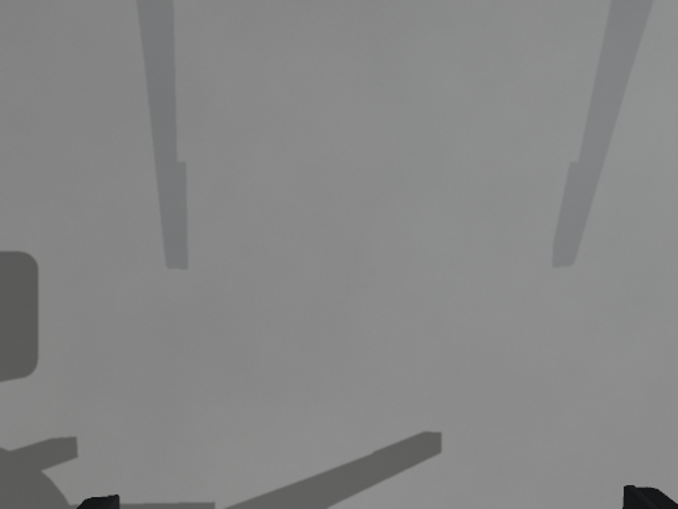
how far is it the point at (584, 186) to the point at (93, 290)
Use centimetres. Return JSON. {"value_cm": 15}
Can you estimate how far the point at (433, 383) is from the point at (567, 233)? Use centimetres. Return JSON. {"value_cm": 6.1}
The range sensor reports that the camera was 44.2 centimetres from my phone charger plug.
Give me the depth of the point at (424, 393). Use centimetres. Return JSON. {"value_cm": 14.9}
